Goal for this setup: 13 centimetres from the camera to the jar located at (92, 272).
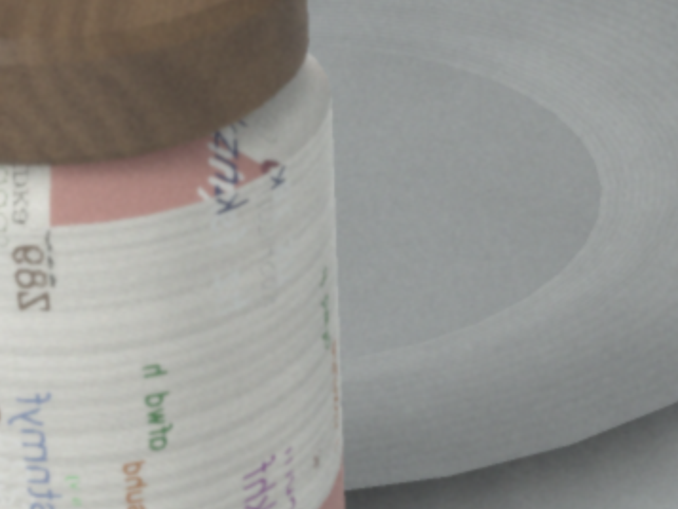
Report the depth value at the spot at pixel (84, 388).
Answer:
21.6 centimetres.
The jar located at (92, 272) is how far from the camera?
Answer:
20.8 centimetres.
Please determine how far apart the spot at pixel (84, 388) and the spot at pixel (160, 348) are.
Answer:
1 centimetre.
